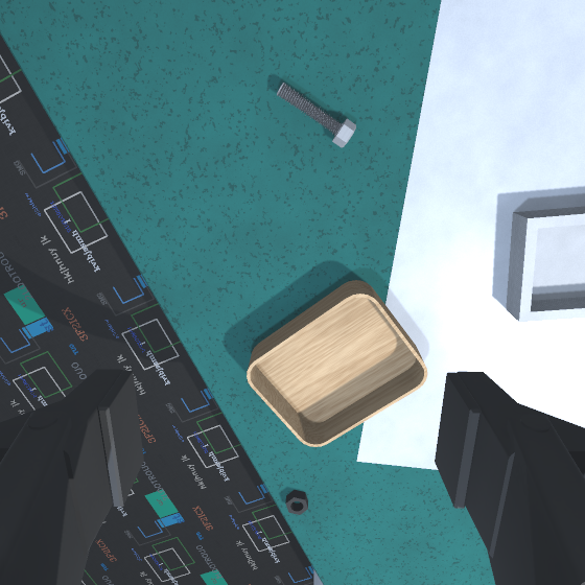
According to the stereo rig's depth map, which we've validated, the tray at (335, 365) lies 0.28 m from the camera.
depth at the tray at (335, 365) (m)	0.28
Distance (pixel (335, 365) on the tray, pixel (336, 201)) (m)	0.1
